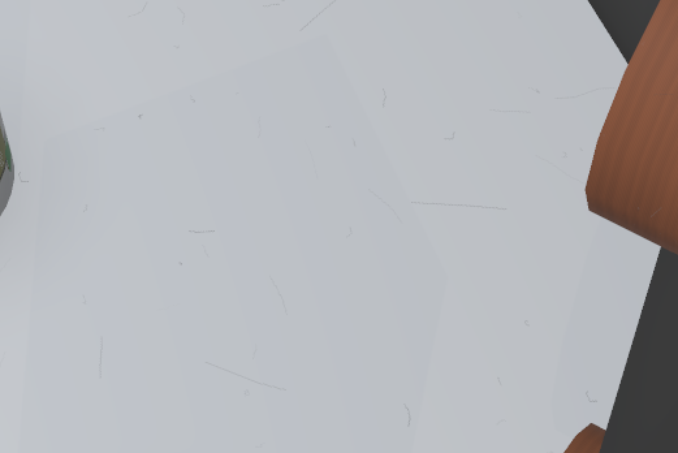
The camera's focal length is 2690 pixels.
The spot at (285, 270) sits 0.96 m from the camera.
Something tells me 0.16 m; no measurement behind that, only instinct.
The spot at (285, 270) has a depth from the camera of 0.96 m.
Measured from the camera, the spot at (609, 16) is 0.71 m away.
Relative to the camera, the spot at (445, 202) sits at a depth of 0.97 m.
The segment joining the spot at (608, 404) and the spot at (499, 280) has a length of 0.06 m.
